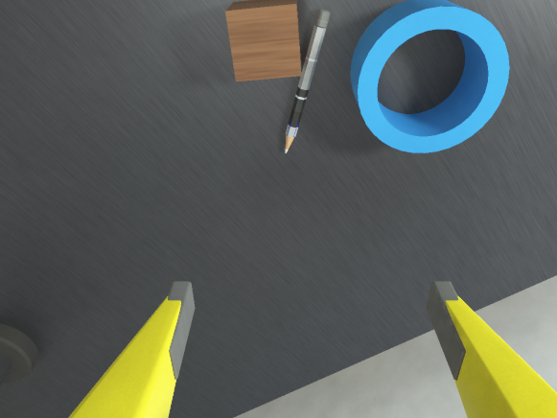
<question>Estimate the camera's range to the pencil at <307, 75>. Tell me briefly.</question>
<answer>Close to 34cm.</answer>
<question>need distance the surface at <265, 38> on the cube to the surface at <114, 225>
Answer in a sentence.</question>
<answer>It's about 25.2cm.</answer>
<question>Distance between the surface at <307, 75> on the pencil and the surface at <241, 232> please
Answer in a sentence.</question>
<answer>My estimate is 17.2cm.</answer>
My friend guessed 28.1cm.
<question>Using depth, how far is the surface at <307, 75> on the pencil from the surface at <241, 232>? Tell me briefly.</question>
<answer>About 17.2cm apart.</answer>
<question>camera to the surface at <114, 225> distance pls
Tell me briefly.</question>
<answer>43.7cm, roughly.</answer>
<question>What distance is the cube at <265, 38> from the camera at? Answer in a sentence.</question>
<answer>It's 29.1cm away.</answer>
